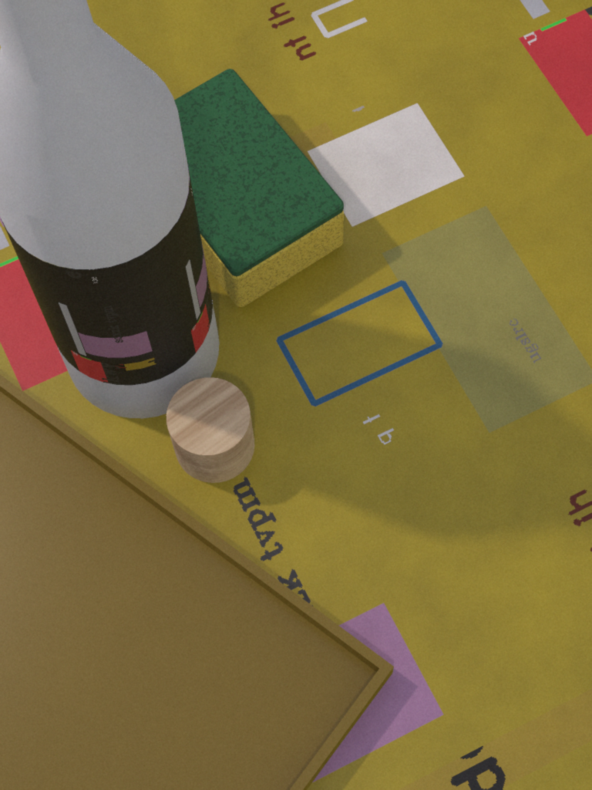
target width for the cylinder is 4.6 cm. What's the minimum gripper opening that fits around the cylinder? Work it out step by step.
Depth ~ 61.6 cm
Edges: (171, 438), (250, 421)
Apparent size = sqrt((250 - 171)**2 + (438 - 421)**2) = 81 px
Focal length ~ 1370 px
True size = depth * apparent size / focal length = 61.6 * 81 / 1370 = 3.6 cm
